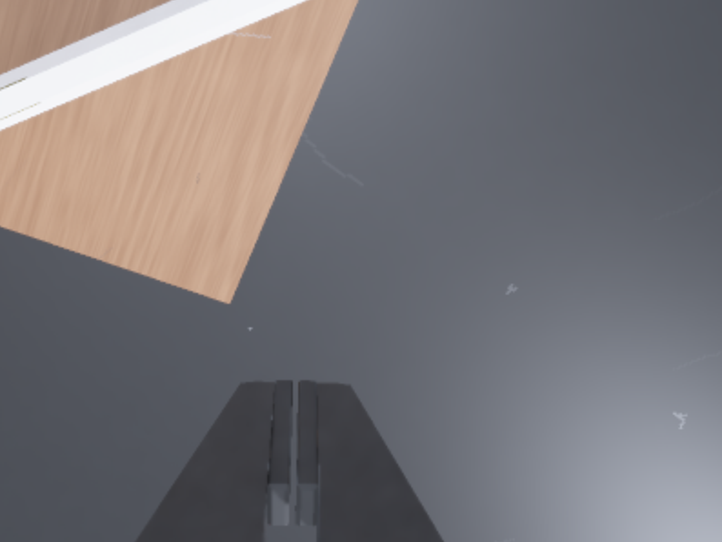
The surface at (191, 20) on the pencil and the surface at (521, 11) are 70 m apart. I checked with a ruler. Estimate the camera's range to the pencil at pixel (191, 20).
It's roughly 139 mm from the lens.

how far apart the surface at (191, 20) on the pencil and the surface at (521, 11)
Roughly 70 mm. The 70 m figure must have the wrong number or unit.

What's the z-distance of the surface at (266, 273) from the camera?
About 178 mm.

